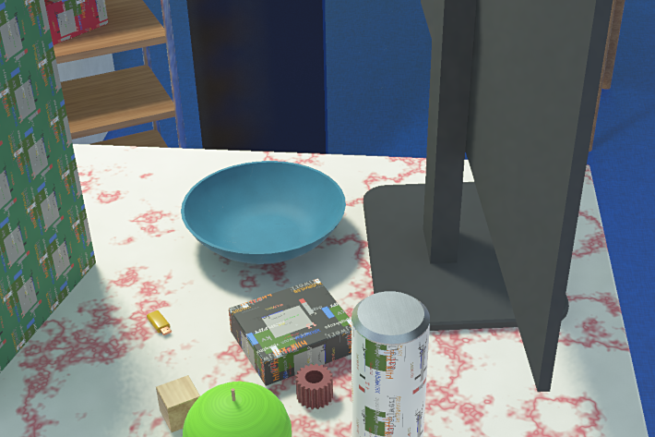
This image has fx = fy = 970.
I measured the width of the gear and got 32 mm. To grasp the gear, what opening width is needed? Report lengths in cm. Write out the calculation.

True size ≈ 3.2 cm (your figure)
There's nothing to calculate: the width is 3.2 cm.
